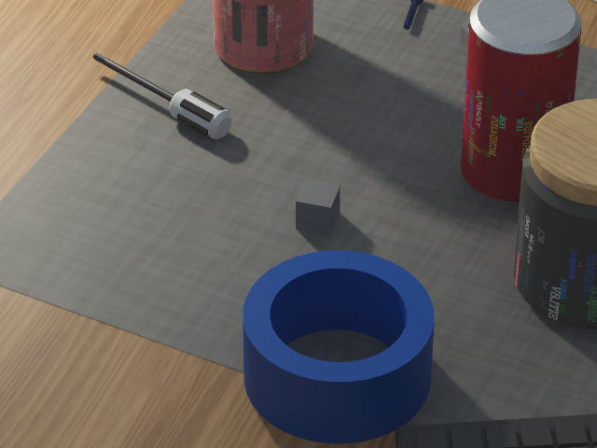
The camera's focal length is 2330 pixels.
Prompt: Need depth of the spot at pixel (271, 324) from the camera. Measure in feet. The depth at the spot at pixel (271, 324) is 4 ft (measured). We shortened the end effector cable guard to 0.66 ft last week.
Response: 4

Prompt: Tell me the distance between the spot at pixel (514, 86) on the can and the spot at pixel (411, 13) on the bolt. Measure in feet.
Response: 0.7

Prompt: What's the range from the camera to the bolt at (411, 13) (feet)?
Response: 4.8

